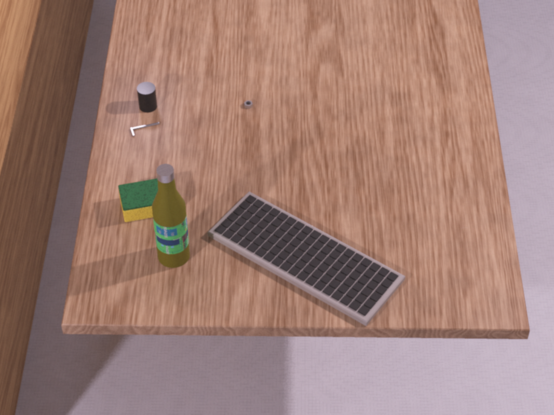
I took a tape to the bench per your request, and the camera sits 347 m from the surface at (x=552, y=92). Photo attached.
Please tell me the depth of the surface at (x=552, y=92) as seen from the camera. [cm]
It looks closer to 347 cm, so I'd double-check that 347 m.
